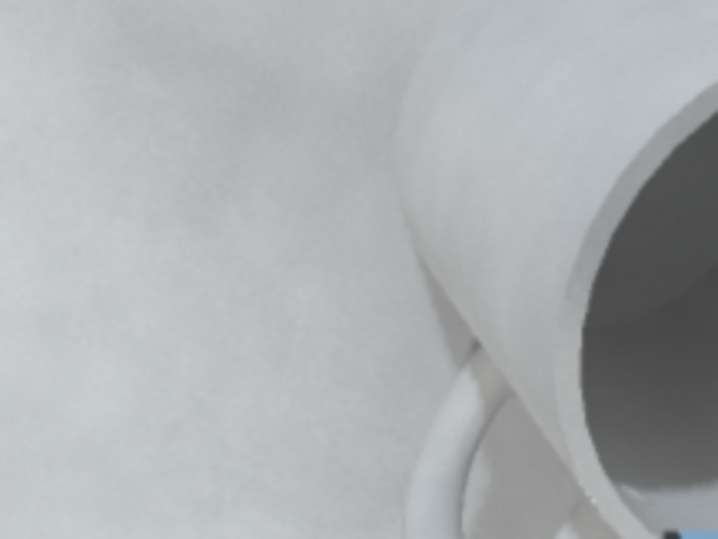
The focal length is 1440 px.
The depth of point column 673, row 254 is 11 inches.
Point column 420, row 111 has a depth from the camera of 9.9 inches.
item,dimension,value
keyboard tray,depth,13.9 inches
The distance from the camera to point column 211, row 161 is 10.4 inches.
